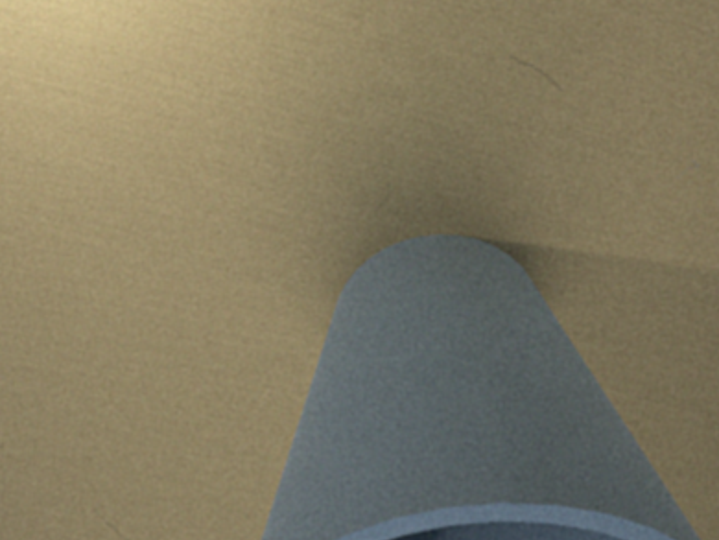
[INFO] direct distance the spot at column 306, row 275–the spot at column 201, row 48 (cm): 5
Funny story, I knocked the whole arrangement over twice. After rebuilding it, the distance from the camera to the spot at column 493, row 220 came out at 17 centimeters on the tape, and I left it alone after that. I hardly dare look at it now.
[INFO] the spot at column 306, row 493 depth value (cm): 10
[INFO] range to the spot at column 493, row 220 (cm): 17
